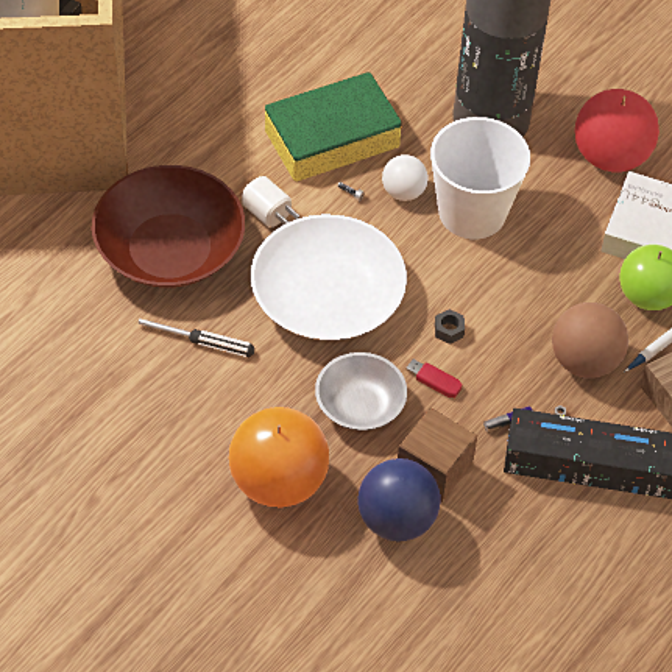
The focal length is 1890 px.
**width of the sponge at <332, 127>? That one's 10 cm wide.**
10 cm wide.

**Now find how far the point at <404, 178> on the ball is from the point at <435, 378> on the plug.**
I get 26 cm.

